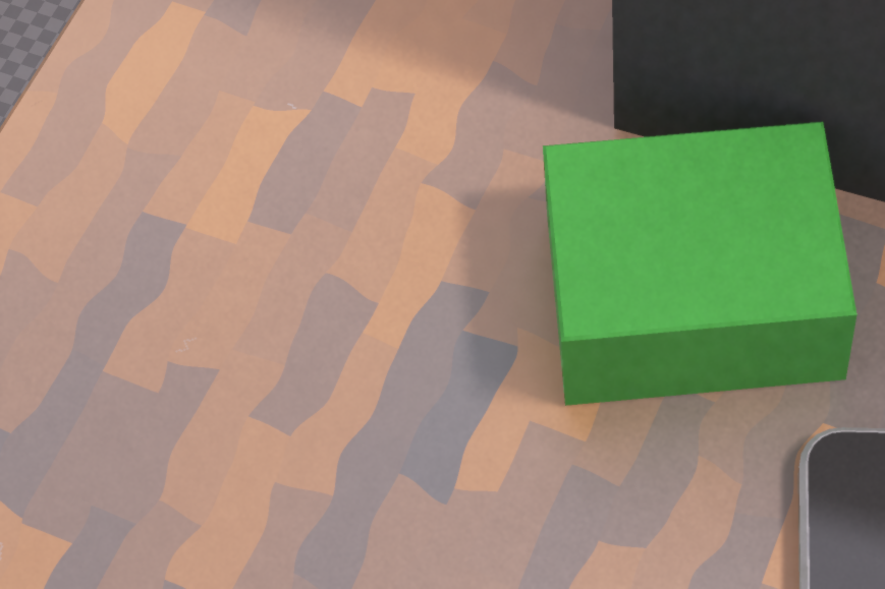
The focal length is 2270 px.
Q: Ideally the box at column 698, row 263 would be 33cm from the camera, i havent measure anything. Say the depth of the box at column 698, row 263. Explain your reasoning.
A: Actual size ≈ 7.0 cm
Endpoints: (553, 275), (844, 248)
Size in the image = sqrt((844 - 553)^2 + (275 - 248)^2) = 292 px
Distance = focal length * actual size / size in the image = 2270 * 7.0 / 292 = 54.4 cm
